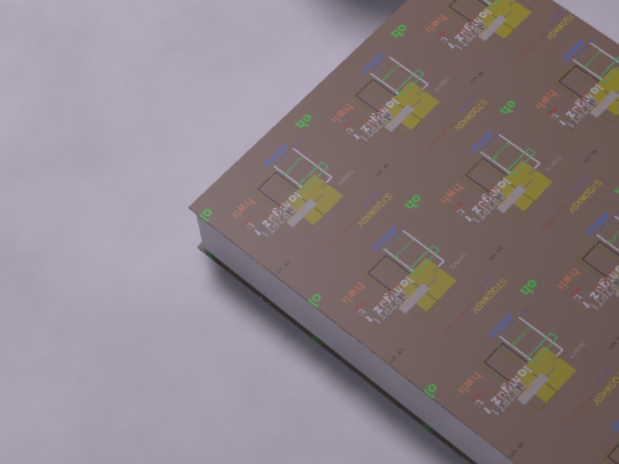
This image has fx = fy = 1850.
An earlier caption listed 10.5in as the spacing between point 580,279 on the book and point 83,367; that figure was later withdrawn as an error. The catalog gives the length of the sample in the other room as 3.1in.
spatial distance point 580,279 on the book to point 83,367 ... 7.6in
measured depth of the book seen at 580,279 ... 27in
